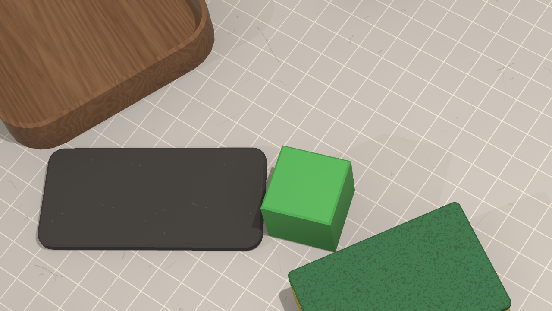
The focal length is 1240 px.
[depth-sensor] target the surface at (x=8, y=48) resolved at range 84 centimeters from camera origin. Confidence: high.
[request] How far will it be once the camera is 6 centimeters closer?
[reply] 78 centimeters
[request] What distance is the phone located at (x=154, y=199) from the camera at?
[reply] 77 centimeters
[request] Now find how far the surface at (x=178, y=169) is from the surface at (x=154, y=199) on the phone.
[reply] 2.5 centimeters
